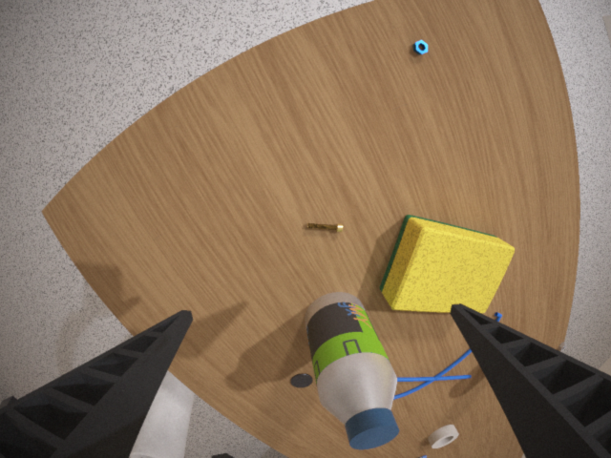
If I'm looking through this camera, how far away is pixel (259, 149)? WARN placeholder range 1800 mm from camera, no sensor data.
187 mm

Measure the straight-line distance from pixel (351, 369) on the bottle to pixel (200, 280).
135 mm

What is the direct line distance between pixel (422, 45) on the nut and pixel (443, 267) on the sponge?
169 mm

